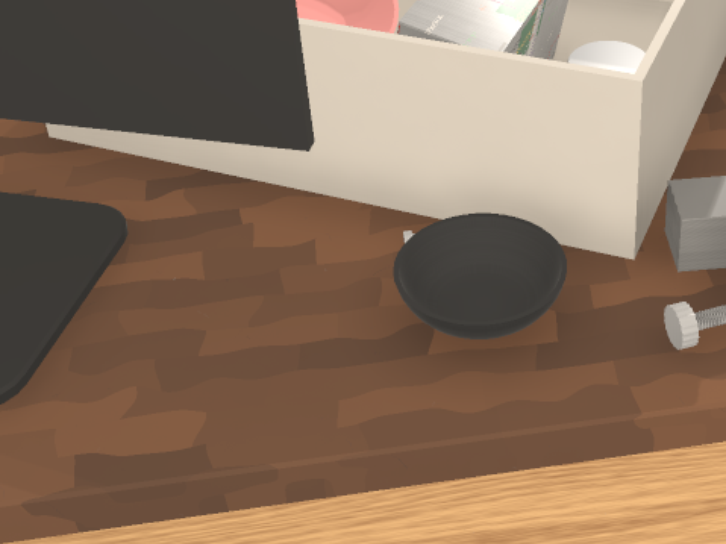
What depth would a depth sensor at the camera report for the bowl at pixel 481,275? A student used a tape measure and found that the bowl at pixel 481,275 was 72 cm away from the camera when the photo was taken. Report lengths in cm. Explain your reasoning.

Distance from the camera ≈ 72.0 cm (from the question)
There's nothing to calculate: the depth is 72.0 cm.
